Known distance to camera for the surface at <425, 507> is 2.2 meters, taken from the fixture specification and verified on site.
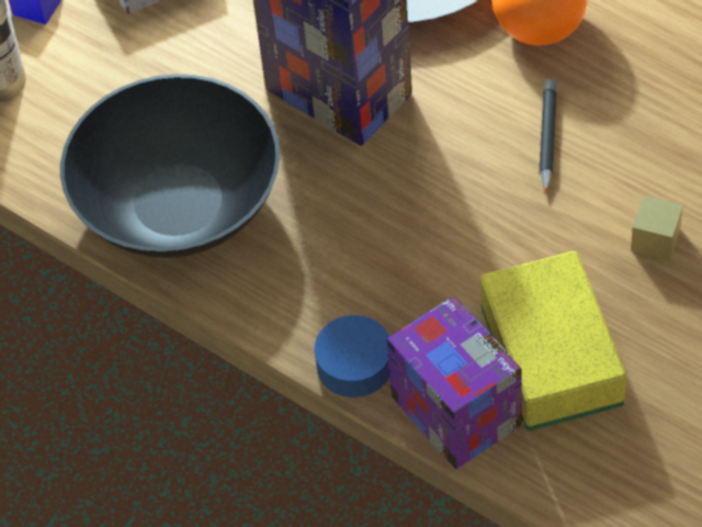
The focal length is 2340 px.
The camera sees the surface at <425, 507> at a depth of 2.2 meters.
